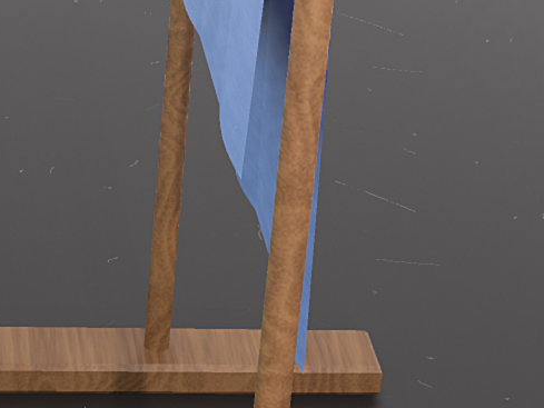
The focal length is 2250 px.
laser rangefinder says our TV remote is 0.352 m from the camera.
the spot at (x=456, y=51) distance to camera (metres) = 1.137
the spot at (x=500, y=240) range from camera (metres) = 0.941
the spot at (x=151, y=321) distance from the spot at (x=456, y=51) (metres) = 0.381
